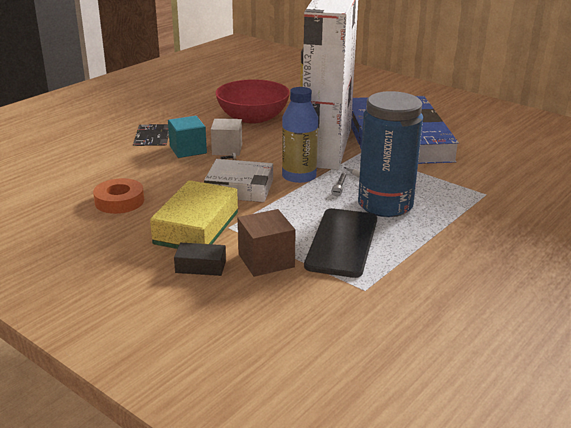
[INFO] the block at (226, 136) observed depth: 113 centimetres
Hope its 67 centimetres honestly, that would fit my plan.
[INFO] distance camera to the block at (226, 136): 113 centimetres
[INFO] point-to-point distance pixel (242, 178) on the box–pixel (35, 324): 36 centimetres
